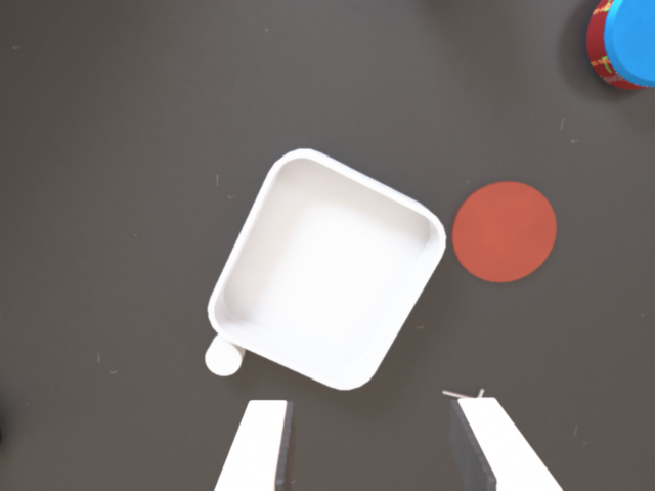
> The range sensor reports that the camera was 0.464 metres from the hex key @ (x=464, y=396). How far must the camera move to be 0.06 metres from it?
0.404 metres
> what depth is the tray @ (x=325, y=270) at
approx. 0.434 metres
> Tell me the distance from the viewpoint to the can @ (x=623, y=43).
approx. 0.357 metres
